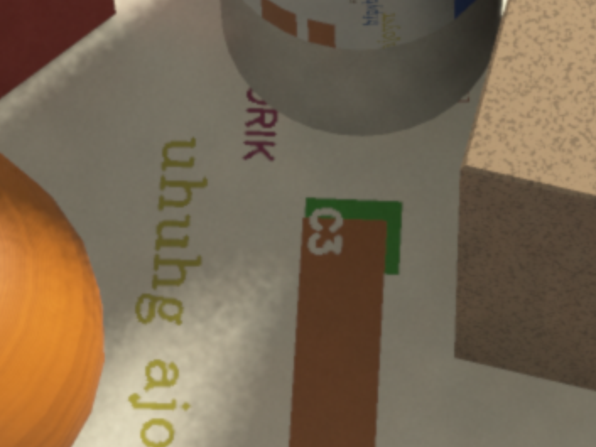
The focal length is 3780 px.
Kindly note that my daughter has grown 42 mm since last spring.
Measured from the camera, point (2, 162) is 730 mm away.
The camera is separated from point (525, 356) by 763 mm.
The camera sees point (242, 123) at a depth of 797 mm.
